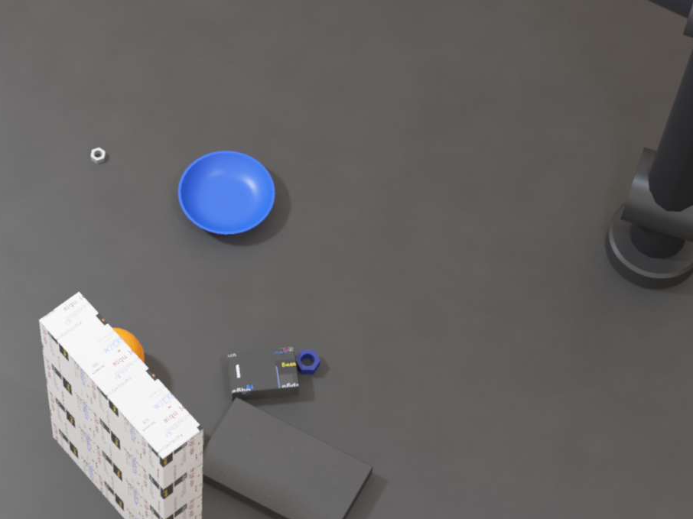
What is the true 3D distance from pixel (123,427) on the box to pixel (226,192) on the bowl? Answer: About 1.7 feet
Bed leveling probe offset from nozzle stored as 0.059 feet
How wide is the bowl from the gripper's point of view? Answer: About 0.4 feet
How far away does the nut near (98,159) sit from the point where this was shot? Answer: About 9.3 feet
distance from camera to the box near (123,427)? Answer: About 7.8 feet
